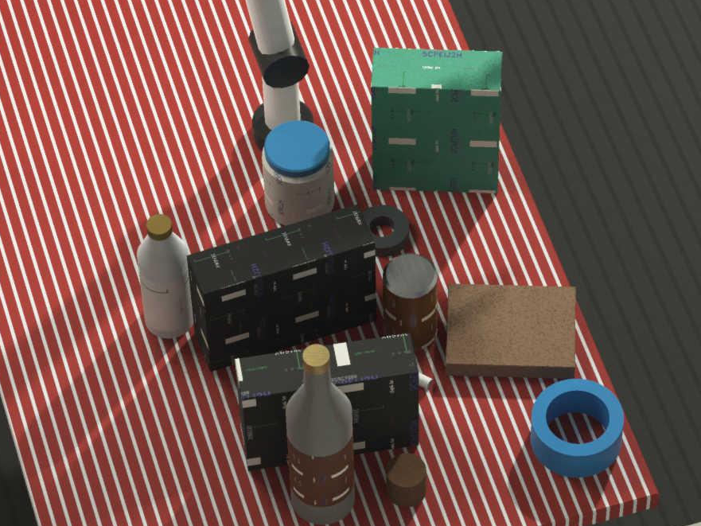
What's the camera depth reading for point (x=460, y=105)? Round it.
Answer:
about 3.9 meters
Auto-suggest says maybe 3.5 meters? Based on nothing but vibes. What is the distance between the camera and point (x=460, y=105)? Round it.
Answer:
about 3.9 meters
